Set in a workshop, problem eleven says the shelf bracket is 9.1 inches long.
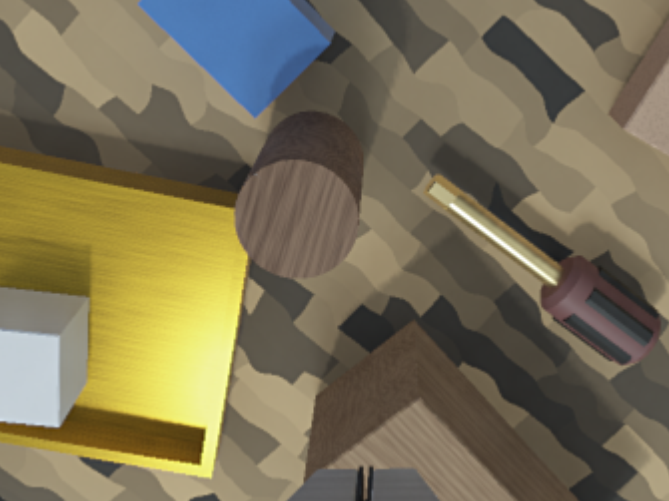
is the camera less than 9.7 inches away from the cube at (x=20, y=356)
Nope.
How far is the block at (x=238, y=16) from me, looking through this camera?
That's 12.8 inches.
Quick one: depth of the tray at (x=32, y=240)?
Roughly 15.2 inches.
